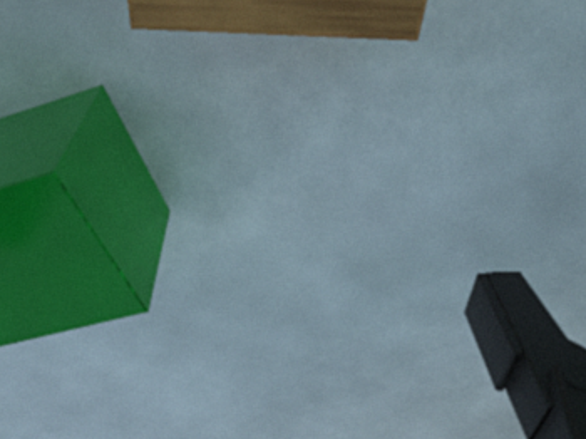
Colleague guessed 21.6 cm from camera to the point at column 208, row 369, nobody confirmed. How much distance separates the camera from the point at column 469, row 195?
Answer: 17.6 cm.
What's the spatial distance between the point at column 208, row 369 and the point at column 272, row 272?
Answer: Estimated: 6.5 cm.
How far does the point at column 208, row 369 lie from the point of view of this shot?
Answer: Somewhere near 22.5 cm.
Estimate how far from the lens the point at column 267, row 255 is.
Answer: Roughly 18.7 cm.
